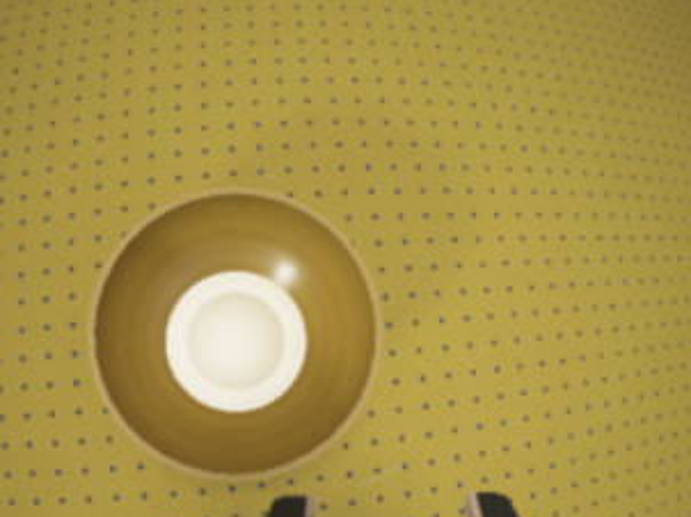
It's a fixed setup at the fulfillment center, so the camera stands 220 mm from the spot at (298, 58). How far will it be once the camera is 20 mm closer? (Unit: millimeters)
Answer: Going by the figure you gave, it's 200 mm.
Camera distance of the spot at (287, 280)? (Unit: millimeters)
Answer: 188 mm.
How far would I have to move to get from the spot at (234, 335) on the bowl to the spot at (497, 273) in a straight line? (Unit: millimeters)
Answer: I get 106 mm.
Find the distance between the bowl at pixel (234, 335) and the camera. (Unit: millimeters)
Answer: That's 182 mm.
